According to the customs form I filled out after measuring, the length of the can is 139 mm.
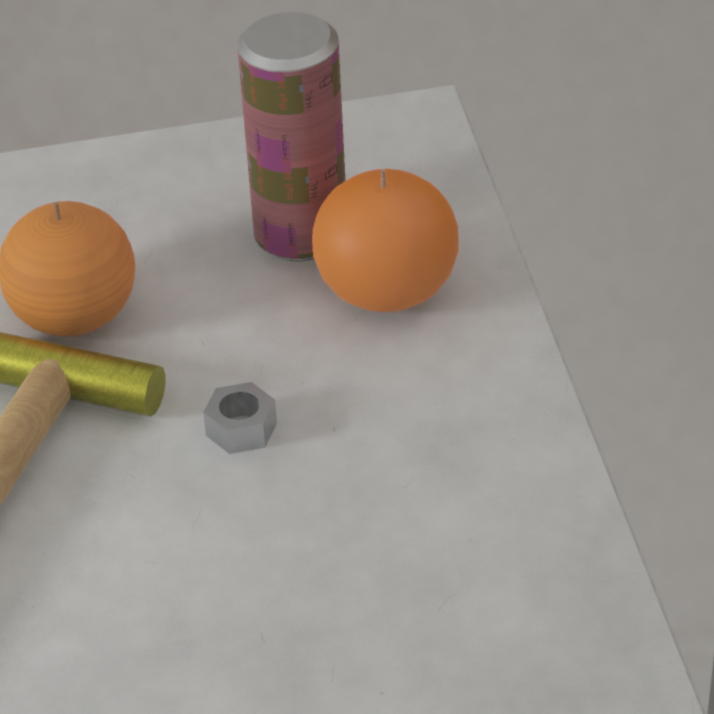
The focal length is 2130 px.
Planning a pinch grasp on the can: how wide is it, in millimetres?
about 52 mm

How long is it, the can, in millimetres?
139 mm

